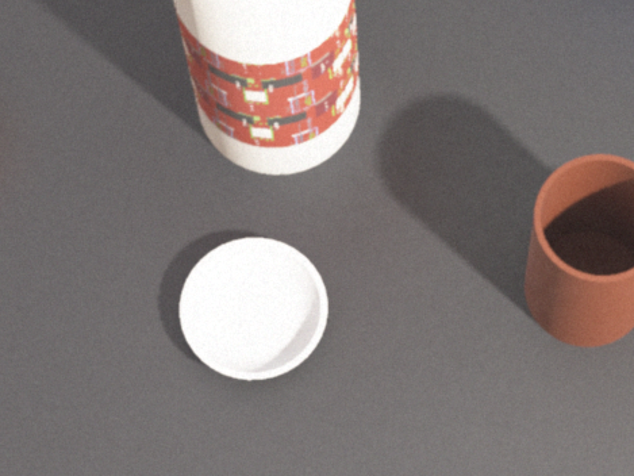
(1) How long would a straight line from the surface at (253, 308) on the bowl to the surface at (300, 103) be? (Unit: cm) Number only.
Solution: 12
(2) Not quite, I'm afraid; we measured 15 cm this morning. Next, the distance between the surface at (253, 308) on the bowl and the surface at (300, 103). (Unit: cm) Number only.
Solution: 15
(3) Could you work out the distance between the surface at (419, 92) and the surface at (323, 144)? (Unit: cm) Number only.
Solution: 8
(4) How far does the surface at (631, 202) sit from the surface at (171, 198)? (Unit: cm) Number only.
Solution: 30
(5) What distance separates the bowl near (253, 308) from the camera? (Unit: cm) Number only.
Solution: 162
